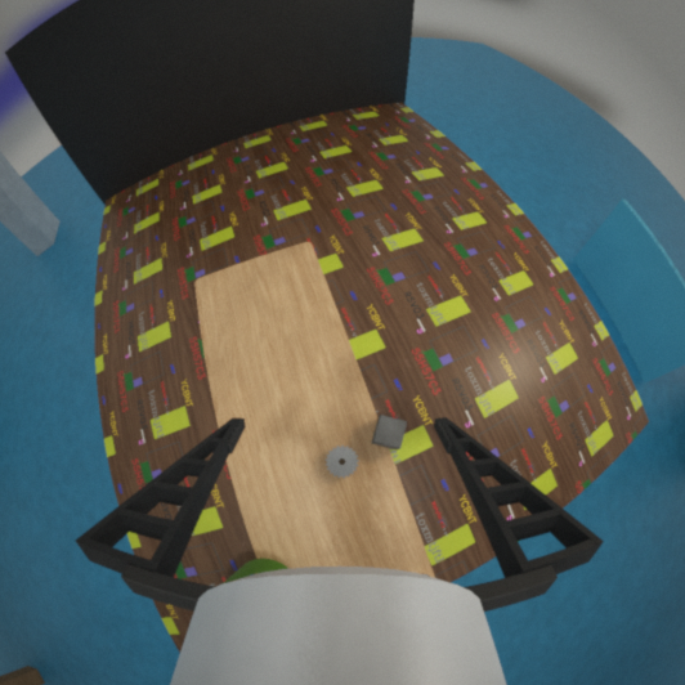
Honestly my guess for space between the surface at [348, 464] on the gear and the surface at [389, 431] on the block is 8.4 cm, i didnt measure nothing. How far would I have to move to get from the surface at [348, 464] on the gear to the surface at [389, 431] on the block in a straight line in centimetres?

Around 6.8 cm.

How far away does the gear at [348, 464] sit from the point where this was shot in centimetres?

Around 38.2 cm.

